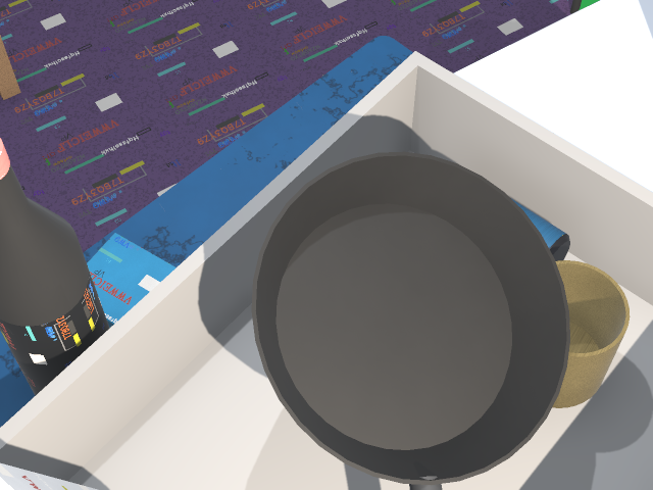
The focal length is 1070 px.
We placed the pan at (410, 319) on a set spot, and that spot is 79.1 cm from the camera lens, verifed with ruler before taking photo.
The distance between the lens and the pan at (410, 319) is 79.1 cm.
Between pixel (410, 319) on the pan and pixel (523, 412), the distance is 10.6 cm.
